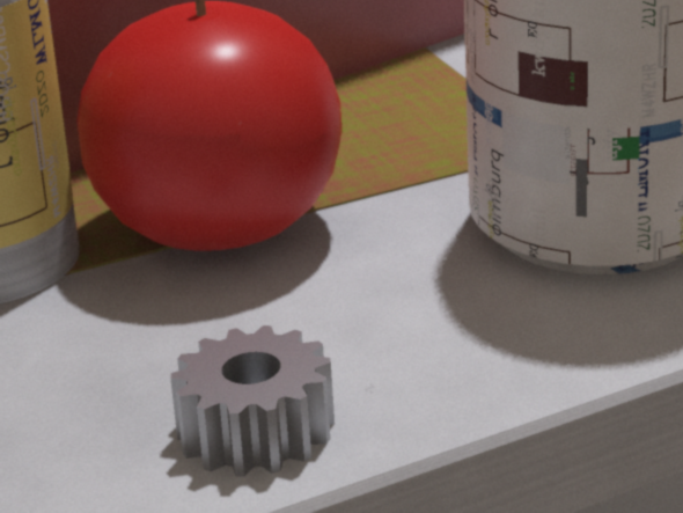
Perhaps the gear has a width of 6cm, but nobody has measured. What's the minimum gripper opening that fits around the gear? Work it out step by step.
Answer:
Distance ≈ 36.3 cm
Opposite edges: (174, 409), (332, 392)
Apparent span = √((332 - 174)² + (409 - 392)²) = 159 px
Focal length ≈ 1720 px
True span = distance · apparent span / focal length = 36.3 · 159 / 1720 = 3.4 cm
